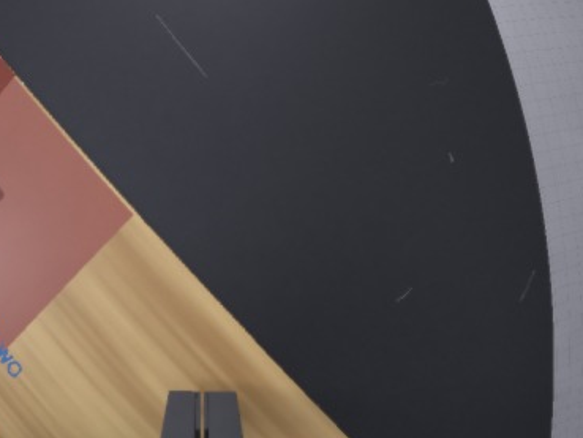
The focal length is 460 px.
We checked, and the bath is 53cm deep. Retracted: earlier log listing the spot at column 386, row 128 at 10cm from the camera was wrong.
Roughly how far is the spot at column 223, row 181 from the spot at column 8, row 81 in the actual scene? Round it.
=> Measured point to point, the spot at column 223, row 181 and the spot at column 8, row 81 are 8cm apart.
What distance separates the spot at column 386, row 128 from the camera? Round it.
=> The spot at column 386, row 128 is at a depth of 12cm.
